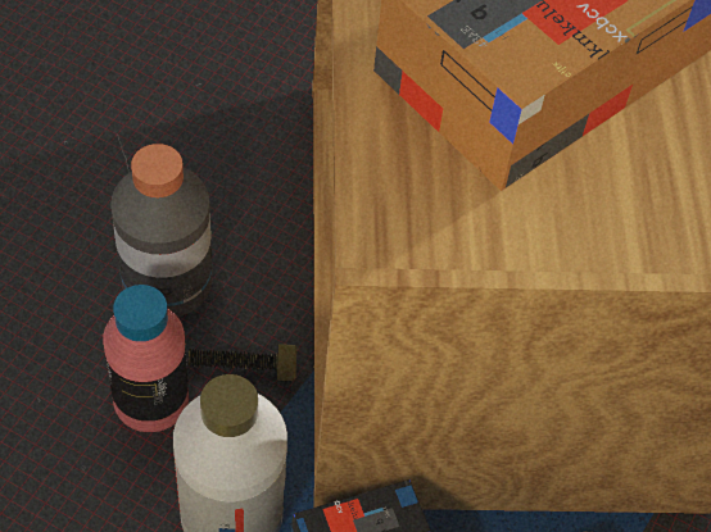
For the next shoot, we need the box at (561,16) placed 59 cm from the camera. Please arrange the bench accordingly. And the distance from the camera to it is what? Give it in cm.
66 cm.
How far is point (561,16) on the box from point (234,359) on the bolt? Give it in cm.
34 cm.
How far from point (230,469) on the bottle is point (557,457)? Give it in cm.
19 cm.
